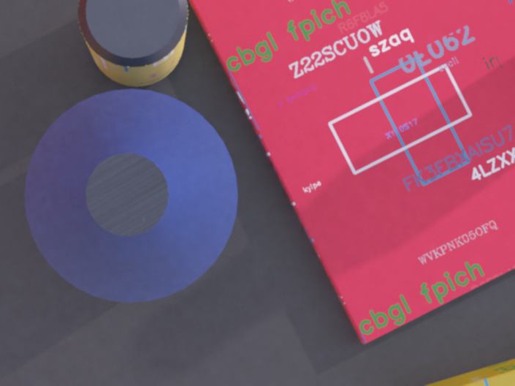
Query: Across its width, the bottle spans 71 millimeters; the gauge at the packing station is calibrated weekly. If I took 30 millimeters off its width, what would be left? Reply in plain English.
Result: That comes to 41 millimeters.
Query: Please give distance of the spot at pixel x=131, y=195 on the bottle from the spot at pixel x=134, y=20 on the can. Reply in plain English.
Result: Straight-line distance, the spot at pixel x=131, y=195 on the bottle to the spot at pixel x=134, y=20 on the can: 161 millimeters.
